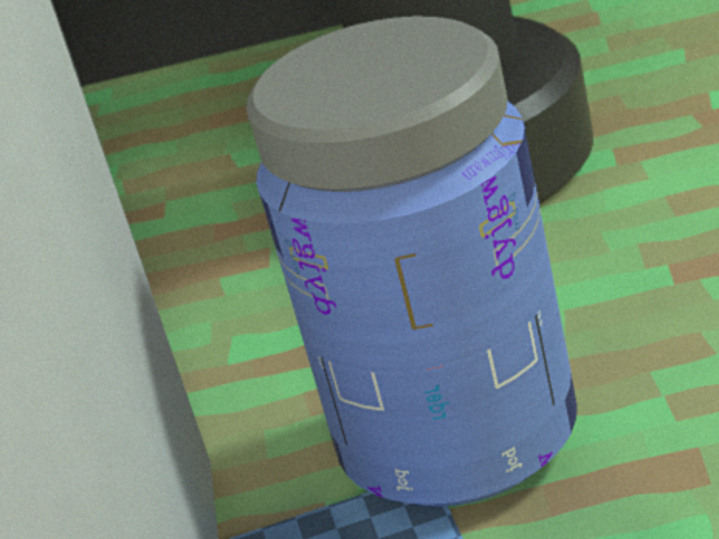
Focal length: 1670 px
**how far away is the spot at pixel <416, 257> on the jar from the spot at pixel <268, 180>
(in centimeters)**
3.9 cm

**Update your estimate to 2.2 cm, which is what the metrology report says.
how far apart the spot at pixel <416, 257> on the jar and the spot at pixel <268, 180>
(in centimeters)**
2.2 cm

